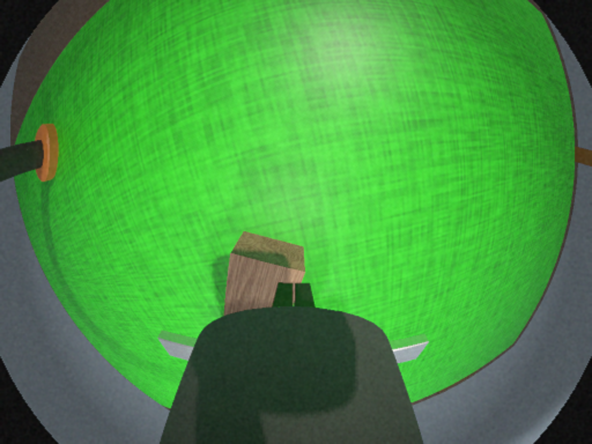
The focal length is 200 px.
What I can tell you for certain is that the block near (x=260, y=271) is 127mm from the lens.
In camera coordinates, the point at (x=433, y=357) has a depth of 241mm.
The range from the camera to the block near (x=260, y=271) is 127mm.
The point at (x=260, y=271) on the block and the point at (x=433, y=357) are 355mm apart.
